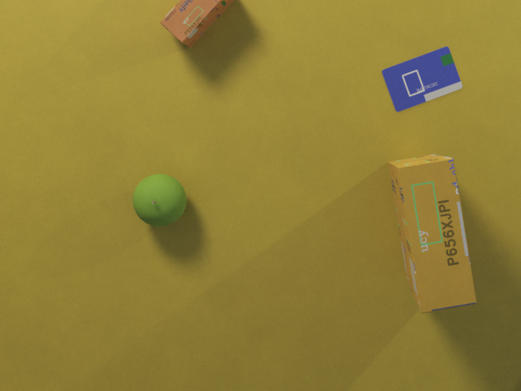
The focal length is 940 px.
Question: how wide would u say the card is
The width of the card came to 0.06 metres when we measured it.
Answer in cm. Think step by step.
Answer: Physical span = 6.0 cm (your figure)
So the width is 6.0 cm.
